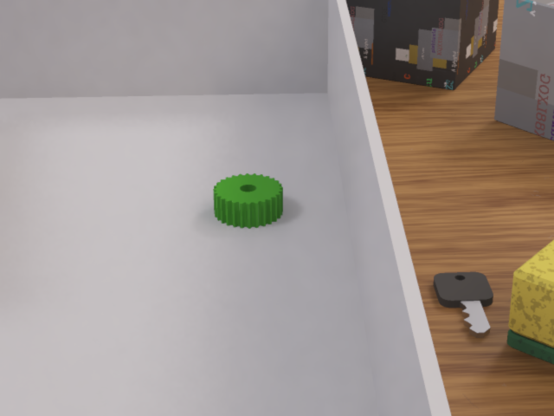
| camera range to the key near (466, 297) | 0.41 m. |
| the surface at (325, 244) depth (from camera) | 0.45 m. |
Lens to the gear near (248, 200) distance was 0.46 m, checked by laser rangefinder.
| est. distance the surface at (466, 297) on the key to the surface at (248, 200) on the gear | 0.11 m. |
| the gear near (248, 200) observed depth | 0.46 m. |
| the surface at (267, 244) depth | 0.45 m. |
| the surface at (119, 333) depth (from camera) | 0.39 m. |
